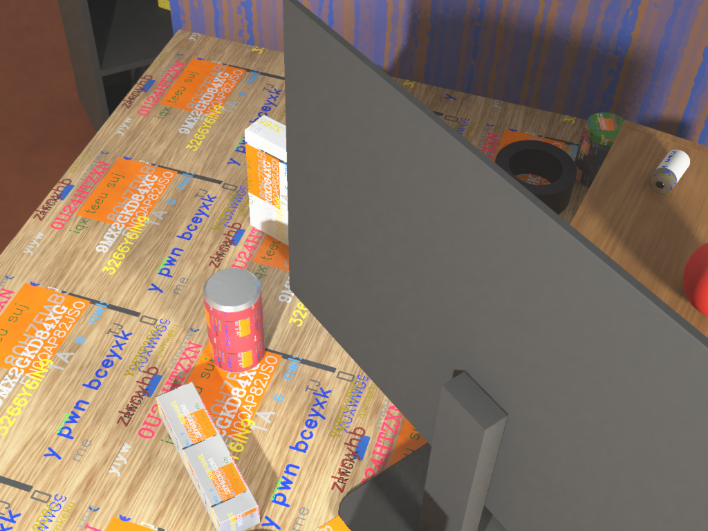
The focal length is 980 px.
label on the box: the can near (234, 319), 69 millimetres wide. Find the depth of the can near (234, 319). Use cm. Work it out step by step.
True span = 6.9 cm (your figure)
Edge pixels: (206, 322), (262, 317)
Span in pixels = √((262 − 206)² + (322 − 317)²) = 56 px
Depth = focal length × true span ÷ span in pixels = 980 × 6.9 ÷ 56 = 120.8 cm
